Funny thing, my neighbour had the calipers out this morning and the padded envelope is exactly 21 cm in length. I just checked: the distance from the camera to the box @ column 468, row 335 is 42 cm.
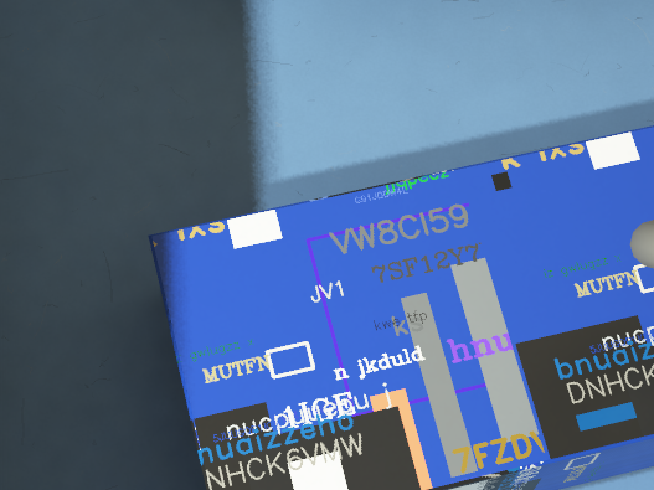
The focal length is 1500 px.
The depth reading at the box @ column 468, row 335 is 42 cm.
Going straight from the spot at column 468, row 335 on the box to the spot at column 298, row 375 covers 5 cm.
